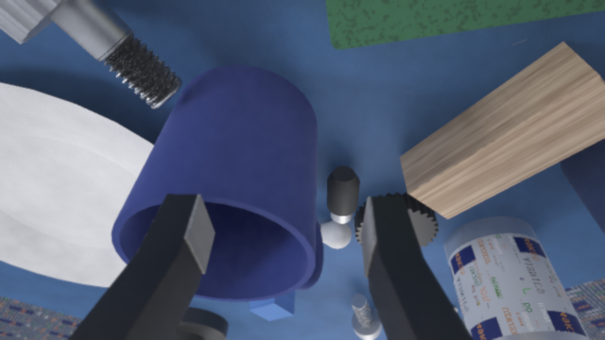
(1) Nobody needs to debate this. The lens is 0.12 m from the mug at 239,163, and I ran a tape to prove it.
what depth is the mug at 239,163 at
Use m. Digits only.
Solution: 0.12
